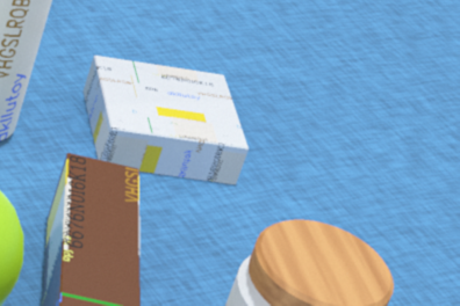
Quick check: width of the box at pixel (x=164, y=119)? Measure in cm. 9.2 cm
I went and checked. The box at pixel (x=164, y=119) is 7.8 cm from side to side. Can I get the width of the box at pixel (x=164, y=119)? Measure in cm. 7.8 cm
